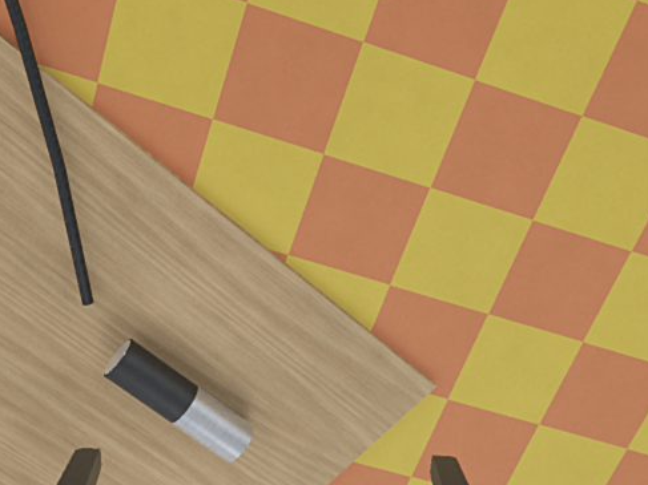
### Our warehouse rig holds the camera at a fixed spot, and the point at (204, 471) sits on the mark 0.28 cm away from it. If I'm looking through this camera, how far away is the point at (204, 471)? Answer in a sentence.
It looks closer to 0.281 m, so I'd double-check that 0.28 cm.

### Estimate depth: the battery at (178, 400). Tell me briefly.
Somewhere near 0.254 m.

